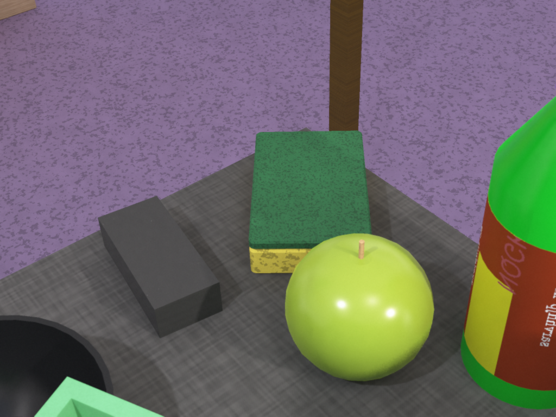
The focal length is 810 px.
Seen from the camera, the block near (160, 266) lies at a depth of 0.441 metres.
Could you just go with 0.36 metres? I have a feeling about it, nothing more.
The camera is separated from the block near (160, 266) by 0.441 metres.
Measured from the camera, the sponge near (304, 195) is 0.478 metres away.
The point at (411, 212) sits 0.502 metres from the camera.
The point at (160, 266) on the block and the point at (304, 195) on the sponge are 0.096 metres apart.
